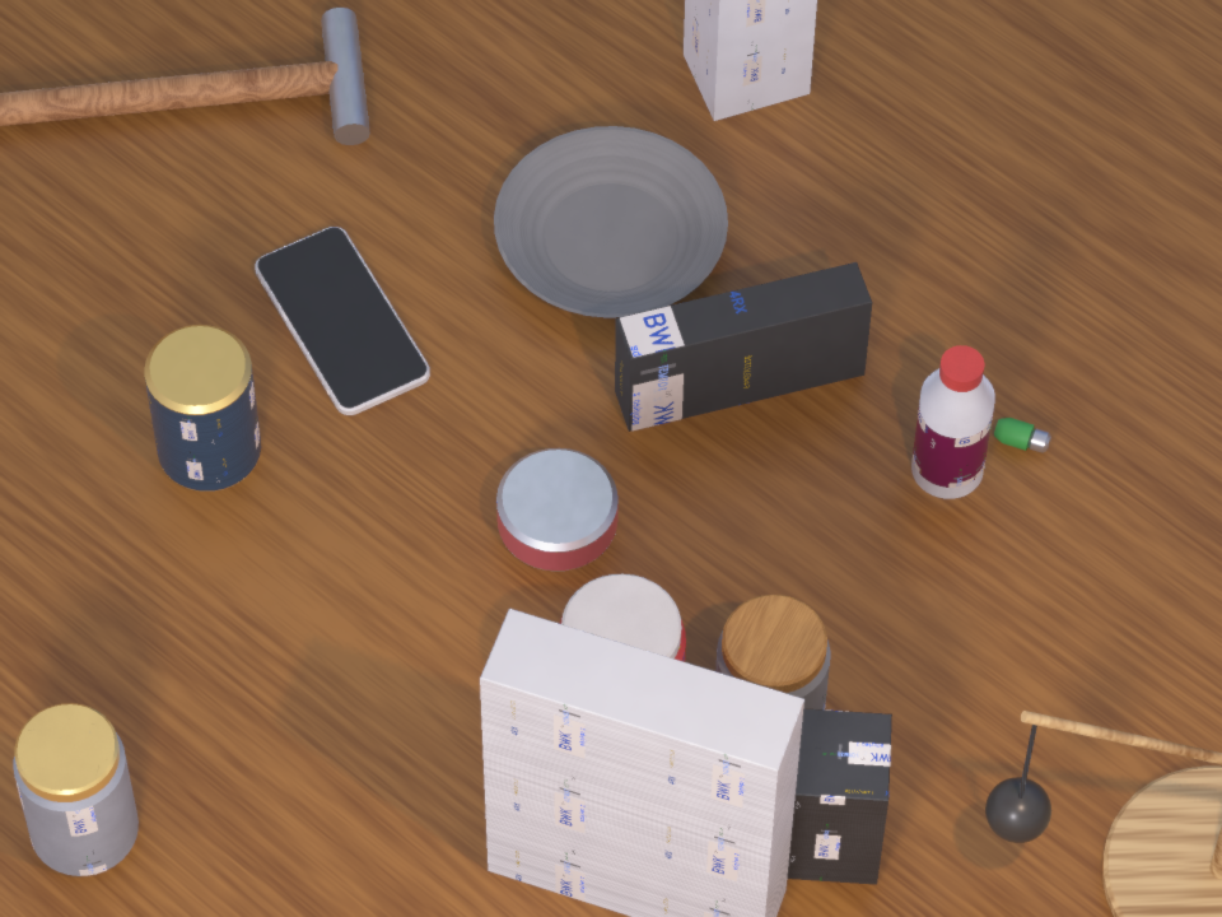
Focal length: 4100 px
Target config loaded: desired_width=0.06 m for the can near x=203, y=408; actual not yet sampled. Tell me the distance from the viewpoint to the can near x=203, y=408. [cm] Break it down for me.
Actual size ≈ 7.2 cm
Opposite edges: (151, 415), (255, 400)
Size in the image = √((255 - 151)² + (415 - 400)²) = 105 px
Depth = focal length · actual size / size in the image = 4100 · 7.2 / 105 = 281.1 cm
